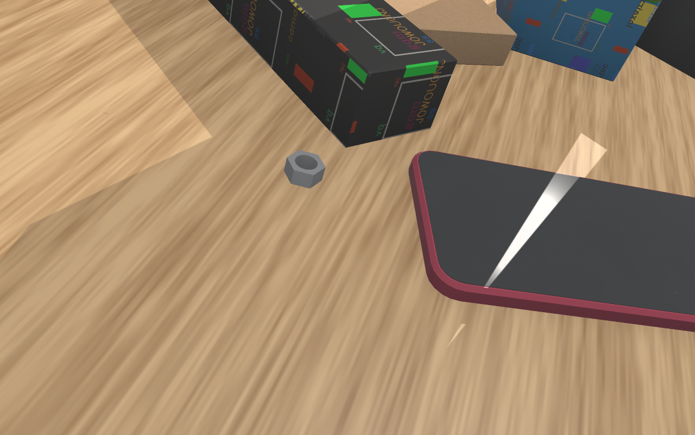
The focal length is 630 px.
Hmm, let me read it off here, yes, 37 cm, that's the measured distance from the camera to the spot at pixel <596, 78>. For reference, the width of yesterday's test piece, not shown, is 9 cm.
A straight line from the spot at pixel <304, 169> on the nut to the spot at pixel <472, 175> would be 6.9 cm long.
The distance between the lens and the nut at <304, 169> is 23 cm.
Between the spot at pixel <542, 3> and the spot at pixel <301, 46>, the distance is 16 cm.
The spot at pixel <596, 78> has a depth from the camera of 37 cm.
